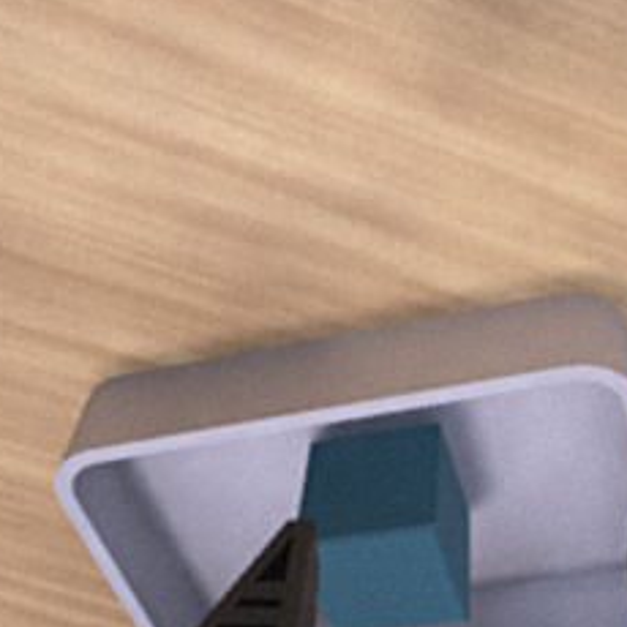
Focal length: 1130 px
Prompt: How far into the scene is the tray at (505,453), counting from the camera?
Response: about 0.24 m

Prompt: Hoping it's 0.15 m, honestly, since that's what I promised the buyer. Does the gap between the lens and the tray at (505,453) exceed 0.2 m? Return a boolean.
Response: true

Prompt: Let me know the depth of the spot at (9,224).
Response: about 0.22 m

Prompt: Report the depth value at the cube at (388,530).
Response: about 0.22 m

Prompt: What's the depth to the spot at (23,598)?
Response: about 0.29 m

